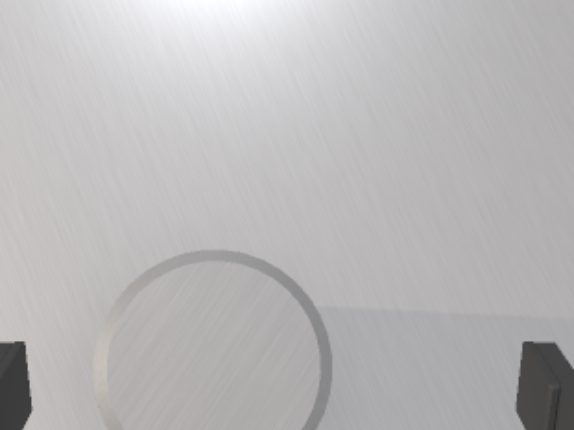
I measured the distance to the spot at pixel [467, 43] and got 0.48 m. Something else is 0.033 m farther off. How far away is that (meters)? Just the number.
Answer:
0.513
